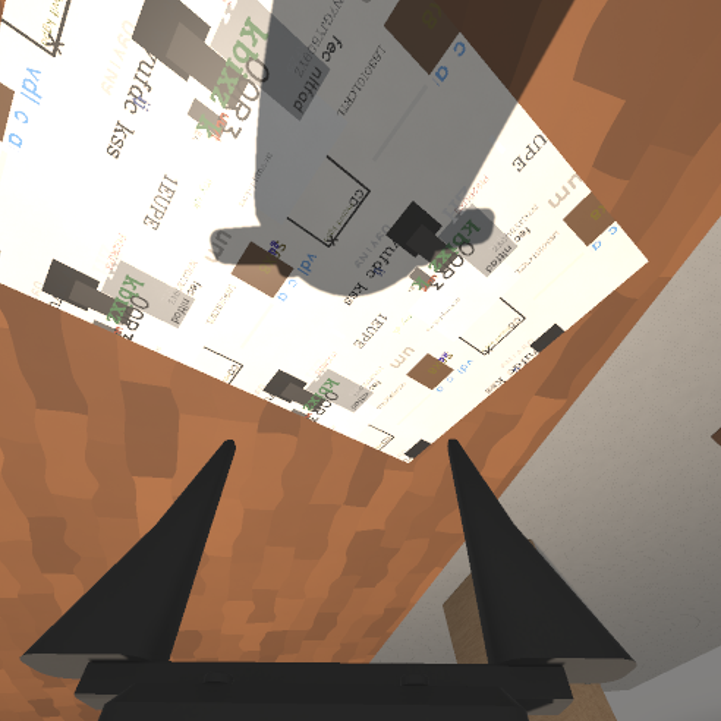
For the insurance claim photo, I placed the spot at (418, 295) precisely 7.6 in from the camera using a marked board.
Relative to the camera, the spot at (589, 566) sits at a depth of 73.2 in.
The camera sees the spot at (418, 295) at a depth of 7.6 in.
